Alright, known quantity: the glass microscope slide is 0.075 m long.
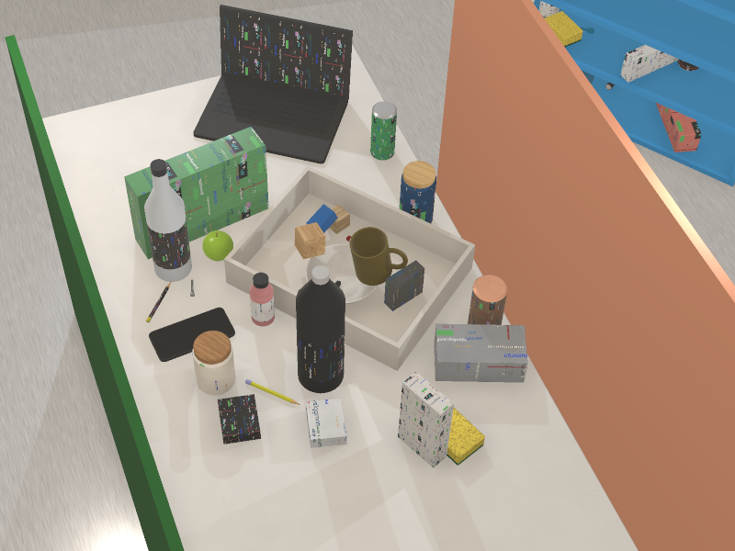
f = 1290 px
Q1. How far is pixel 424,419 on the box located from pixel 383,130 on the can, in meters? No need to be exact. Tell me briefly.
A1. I get 0.7 m.

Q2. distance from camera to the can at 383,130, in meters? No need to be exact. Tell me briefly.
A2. It's about 2.7 m away.

